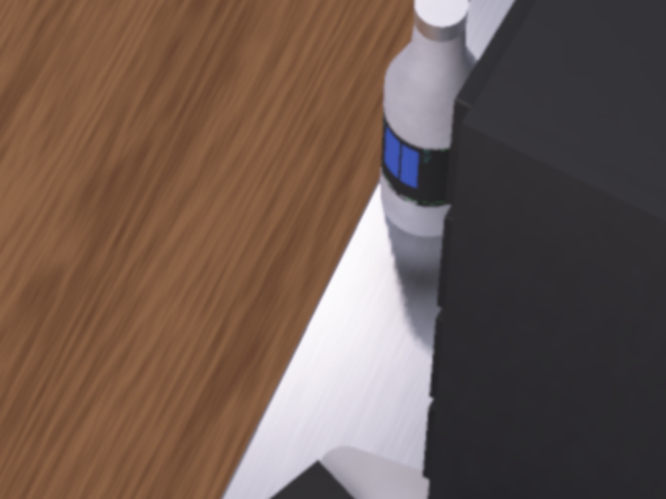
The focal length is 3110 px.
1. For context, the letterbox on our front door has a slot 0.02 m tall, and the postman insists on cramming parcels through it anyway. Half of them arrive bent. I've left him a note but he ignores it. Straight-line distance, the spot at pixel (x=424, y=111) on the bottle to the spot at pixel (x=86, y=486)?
Around 1 m.
